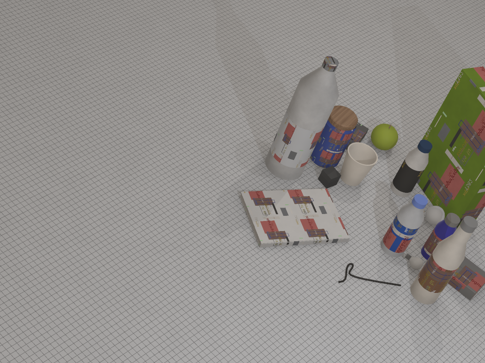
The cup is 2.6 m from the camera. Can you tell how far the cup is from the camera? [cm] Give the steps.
Distance = 260.0 cm (your figure)
Answer: 260.0 cm
